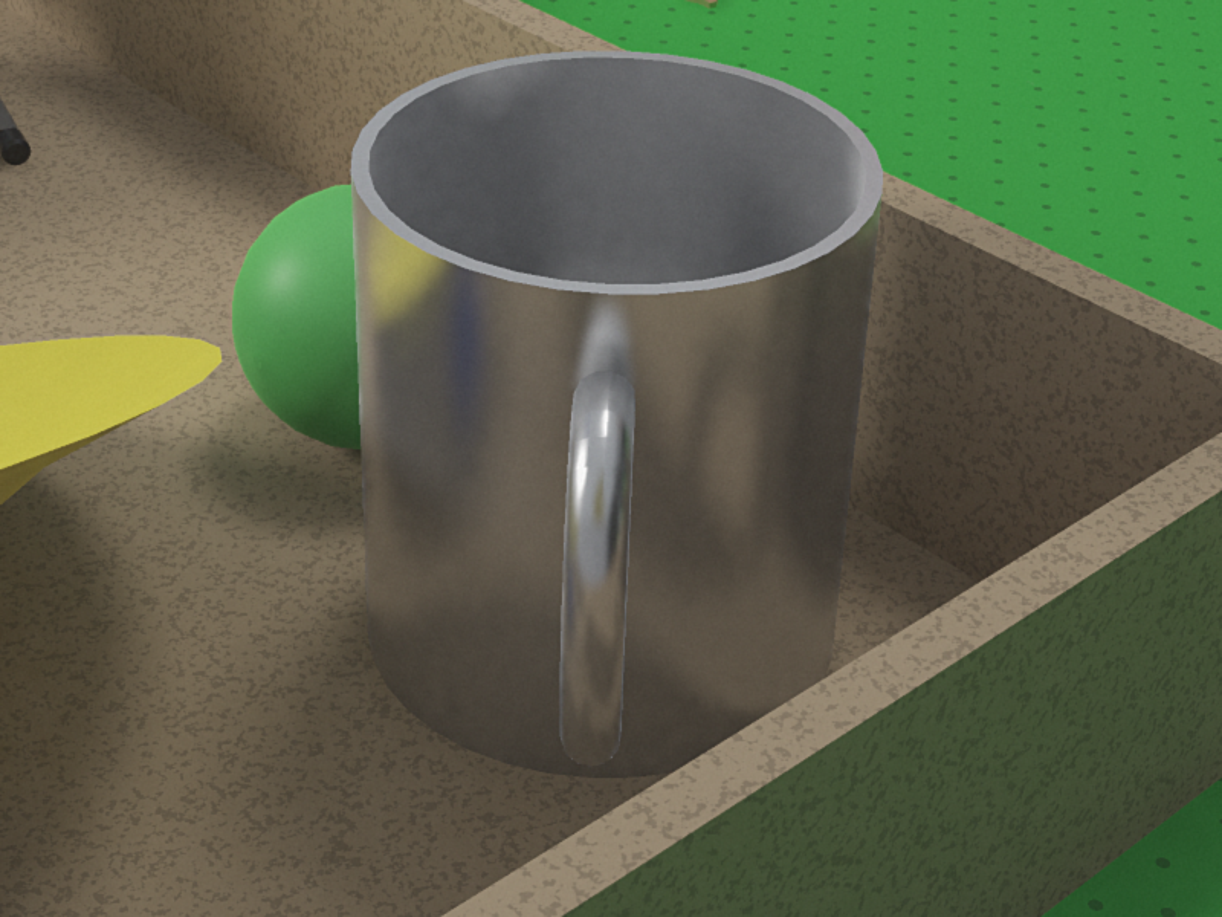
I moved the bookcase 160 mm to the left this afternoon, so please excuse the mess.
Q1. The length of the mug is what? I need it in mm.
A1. About 135 mm.

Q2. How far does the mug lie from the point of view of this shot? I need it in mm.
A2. About 366 mm.

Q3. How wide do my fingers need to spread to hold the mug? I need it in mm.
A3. About 88 mm.

